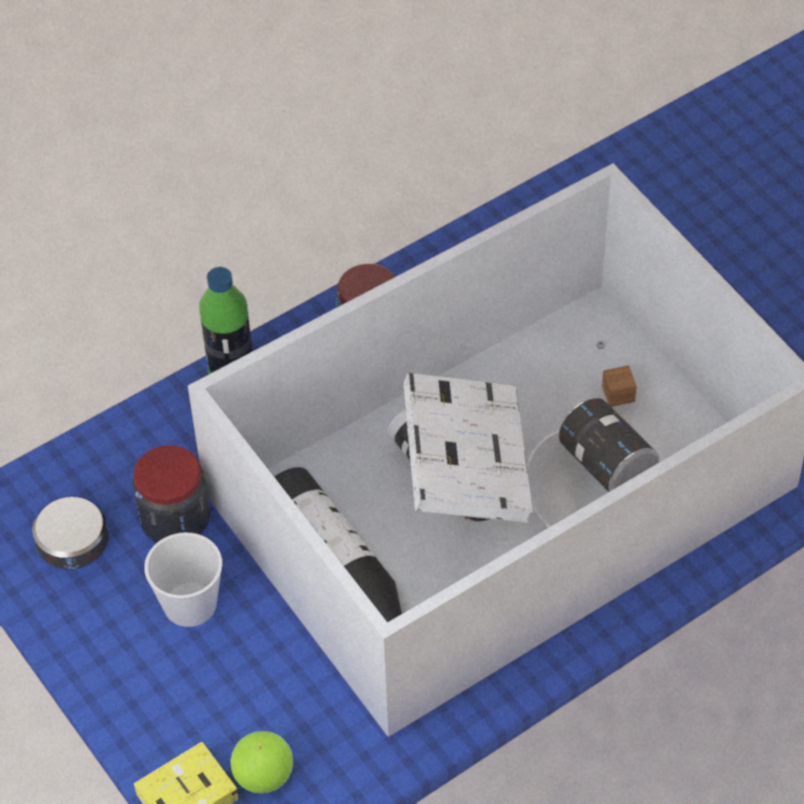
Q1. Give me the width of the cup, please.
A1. About 0.09 metres

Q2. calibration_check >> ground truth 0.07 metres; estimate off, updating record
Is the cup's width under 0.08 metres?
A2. Yes

